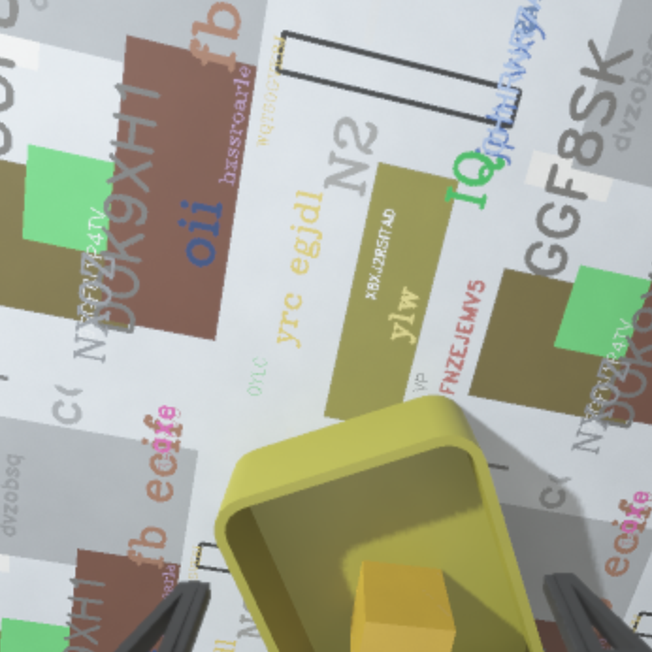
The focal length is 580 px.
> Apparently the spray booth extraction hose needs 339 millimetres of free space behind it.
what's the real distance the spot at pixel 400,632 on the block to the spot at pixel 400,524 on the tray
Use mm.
43 millimetres.
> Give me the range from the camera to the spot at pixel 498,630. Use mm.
270 millimetres.
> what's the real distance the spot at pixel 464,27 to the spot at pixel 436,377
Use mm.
132 millimetres.
